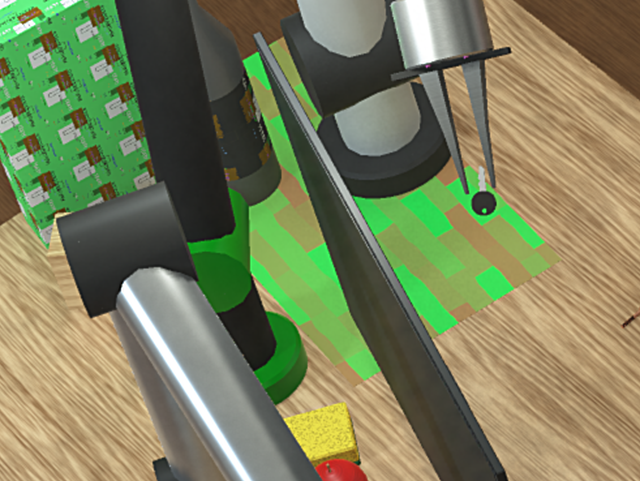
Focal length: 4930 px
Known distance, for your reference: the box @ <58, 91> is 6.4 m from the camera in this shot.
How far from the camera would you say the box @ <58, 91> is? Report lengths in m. 6.4
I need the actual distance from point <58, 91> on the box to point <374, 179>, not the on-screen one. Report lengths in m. 0.43
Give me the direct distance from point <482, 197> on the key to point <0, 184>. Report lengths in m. 2.57
